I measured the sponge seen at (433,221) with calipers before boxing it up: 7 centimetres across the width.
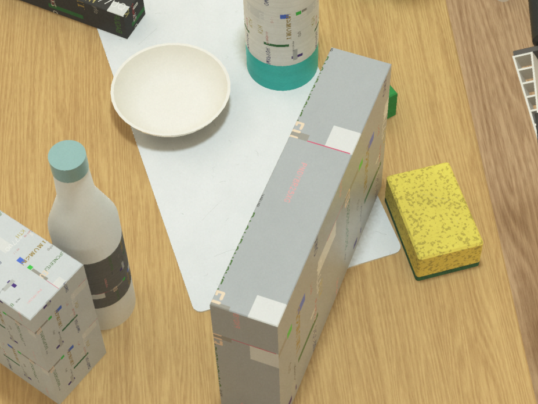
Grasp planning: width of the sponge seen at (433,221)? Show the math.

Physical size = 7.0 cm (your figure)
Answer: 7.0 cm
